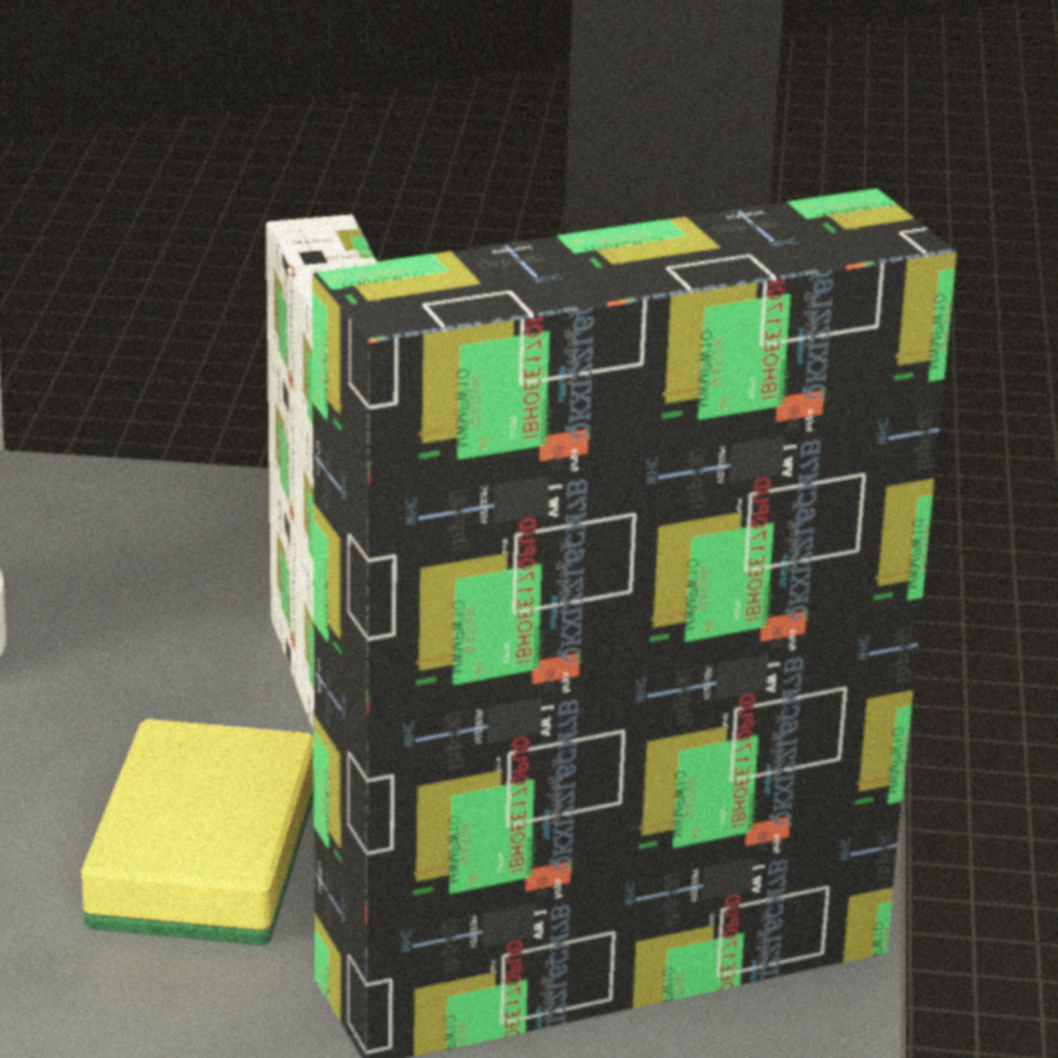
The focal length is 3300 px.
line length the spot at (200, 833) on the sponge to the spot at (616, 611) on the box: 0.208 m
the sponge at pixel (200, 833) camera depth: 1.189 m
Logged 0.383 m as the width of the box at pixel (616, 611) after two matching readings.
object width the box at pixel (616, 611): 0.383 m
